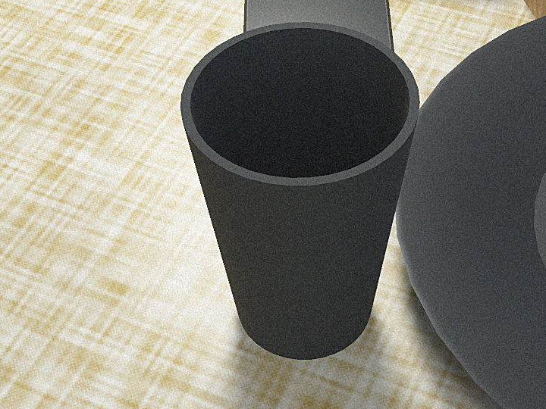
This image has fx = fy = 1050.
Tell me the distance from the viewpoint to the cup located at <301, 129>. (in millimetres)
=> 365 millimetres.
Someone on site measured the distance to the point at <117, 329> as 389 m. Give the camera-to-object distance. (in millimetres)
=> Roughly 389 millimetres. The 389 m figure must have the wrong number or unit.
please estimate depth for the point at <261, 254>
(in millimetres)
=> 325 millimetres.
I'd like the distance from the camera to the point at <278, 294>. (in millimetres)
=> 341 millimetres.
